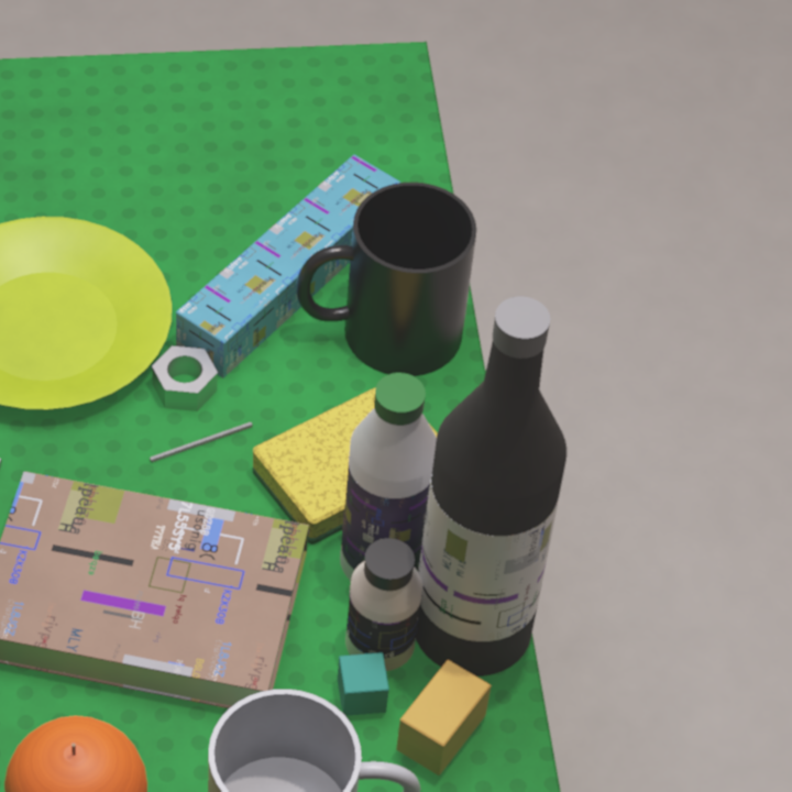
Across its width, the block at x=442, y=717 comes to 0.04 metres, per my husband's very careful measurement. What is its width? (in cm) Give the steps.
True size: about 4.0 cm (your figure)
So the width is 4.0 cm.
